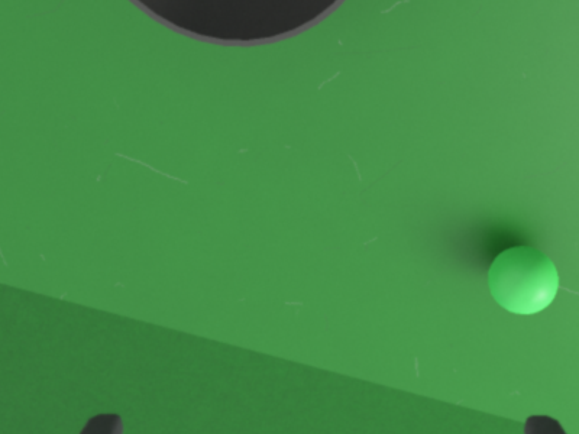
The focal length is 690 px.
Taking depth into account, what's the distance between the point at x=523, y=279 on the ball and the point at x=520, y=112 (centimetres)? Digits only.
9.5
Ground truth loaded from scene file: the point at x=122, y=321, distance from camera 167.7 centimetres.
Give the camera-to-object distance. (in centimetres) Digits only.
167.7
